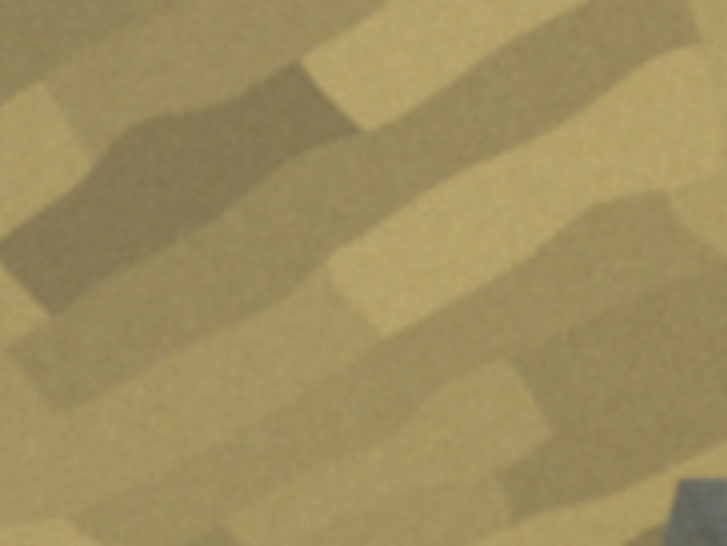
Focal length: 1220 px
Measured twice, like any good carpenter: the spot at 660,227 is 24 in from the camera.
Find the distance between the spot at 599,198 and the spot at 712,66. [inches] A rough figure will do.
3 in
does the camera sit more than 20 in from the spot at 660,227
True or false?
true
